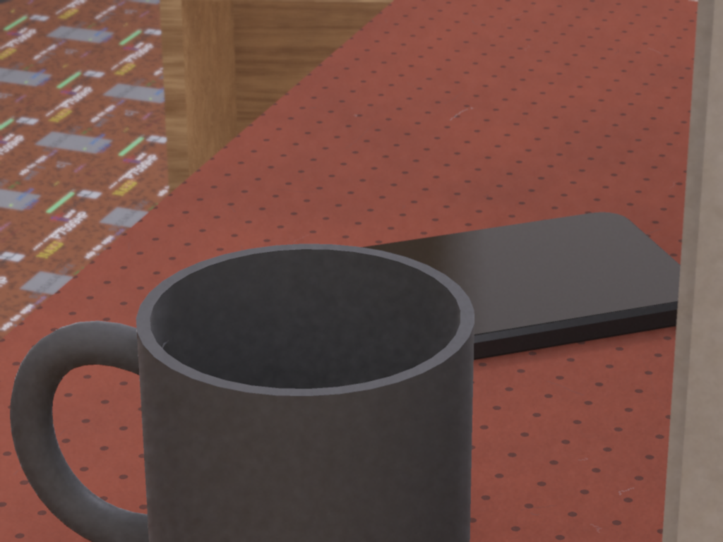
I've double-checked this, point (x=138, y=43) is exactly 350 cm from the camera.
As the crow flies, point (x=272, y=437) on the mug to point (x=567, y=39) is 51.7 cm.
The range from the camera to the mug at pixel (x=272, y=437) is 46.4 cm.
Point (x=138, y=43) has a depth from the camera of 350 cm.
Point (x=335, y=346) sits 53.9 cm from the camera.
